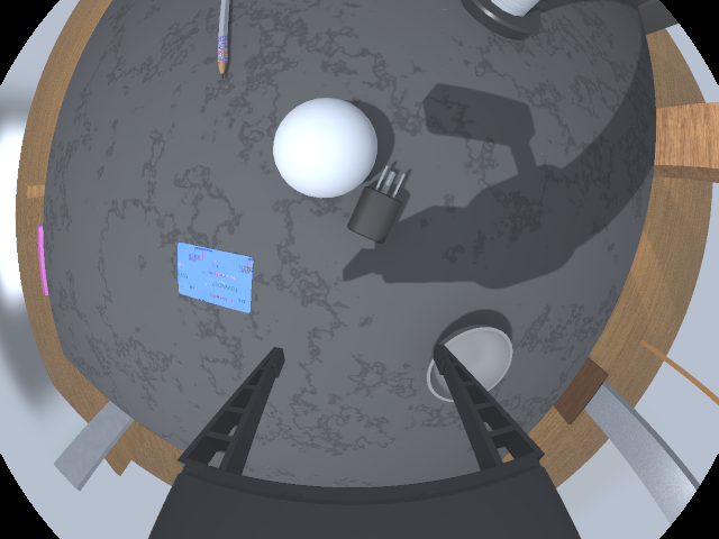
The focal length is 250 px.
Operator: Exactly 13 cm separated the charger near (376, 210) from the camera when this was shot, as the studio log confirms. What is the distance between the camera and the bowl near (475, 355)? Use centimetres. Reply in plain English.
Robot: 18.1 centimeters from the camera.
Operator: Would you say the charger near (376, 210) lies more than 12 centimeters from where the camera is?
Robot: Yes
